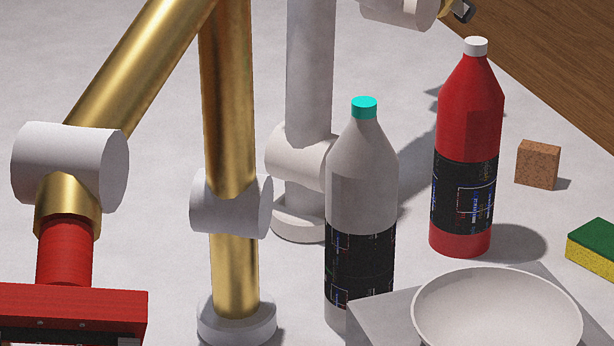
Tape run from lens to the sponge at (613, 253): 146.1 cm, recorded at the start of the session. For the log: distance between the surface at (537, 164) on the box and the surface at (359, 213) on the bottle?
47.6 cm
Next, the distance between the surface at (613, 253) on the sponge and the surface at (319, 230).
39.4 cm
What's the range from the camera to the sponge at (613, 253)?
146.1 cm
